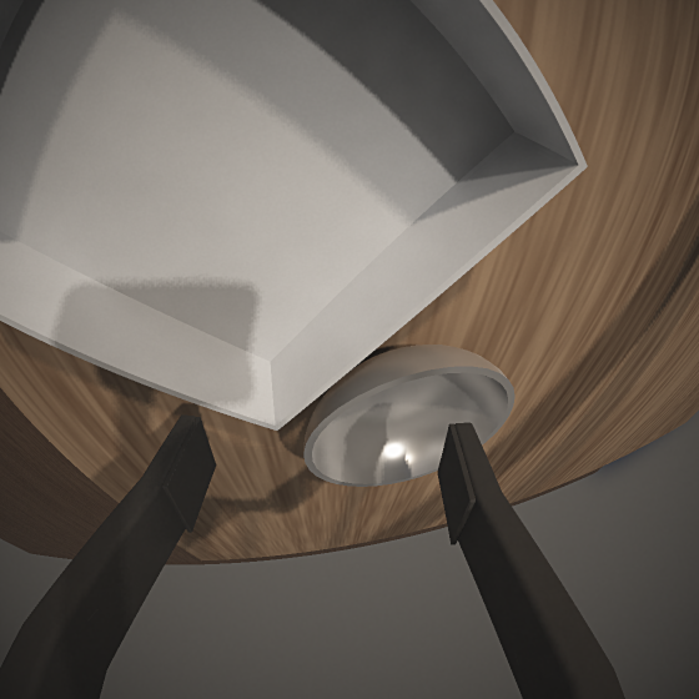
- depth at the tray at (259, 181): 3.1 inches
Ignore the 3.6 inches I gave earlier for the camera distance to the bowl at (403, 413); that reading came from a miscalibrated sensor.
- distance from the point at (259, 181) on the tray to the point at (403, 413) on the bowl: 4.8 inches
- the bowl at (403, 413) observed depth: 6.5 inches
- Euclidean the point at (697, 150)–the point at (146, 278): 8.6 inches
